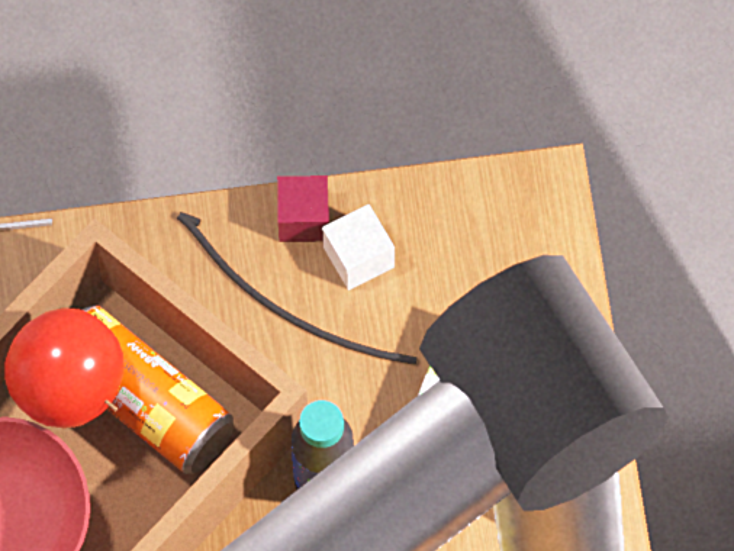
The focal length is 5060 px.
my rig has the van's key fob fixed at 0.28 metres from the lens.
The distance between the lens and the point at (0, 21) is 4.46 metres.
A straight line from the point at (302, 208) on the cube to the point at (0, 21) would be 0.9 metres long.
